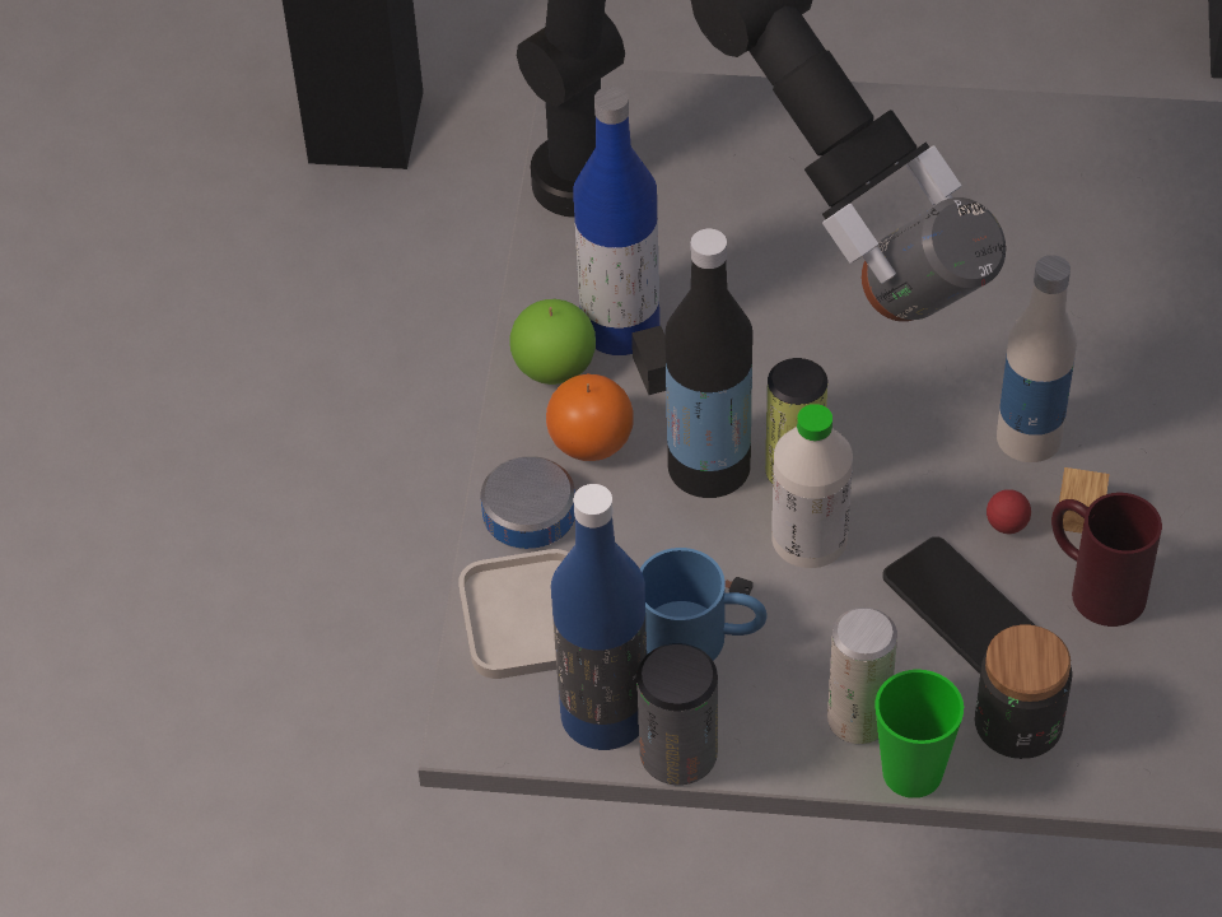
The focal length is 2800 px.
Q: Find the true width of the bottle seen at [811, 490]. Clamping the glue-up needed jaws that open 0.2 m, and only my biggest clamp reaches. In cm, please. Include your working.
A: Distance ≈ 242.5 cm
Edges: (772, 484), (850, 487)
Span in the image = √((850 - 772)² + (487 - 484)²) = 78 px
Physical span = distance · span in the image / focal length = 242.5 · 78 / 2800 = 6.8 cm
